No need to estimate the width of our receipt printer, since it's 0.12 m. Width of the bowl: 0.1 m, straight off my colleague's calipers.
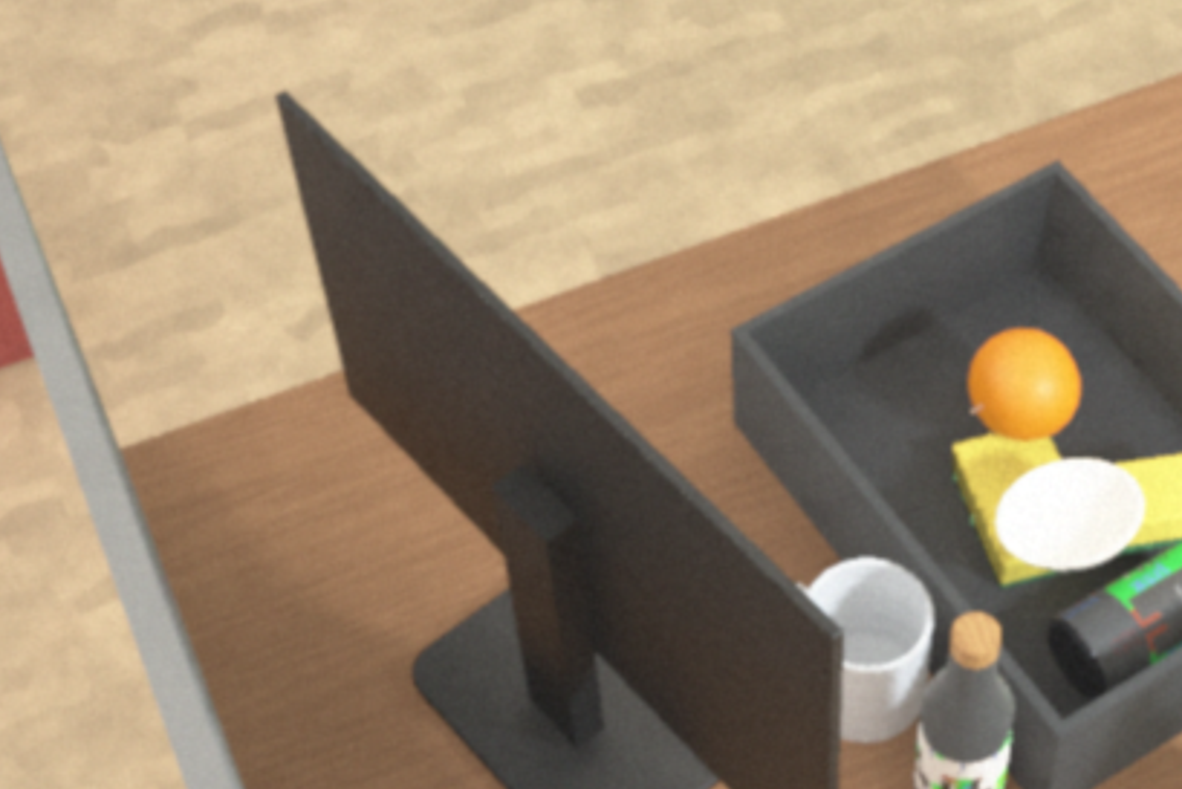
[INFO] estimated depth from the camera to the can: 1.7 m
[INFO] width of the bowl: 0.1 m
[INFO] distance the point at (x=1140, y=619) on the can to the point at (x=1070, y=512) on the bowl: 0.1 m
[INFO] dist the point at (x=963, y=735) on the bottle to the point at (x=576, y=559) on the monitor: 0.3 m
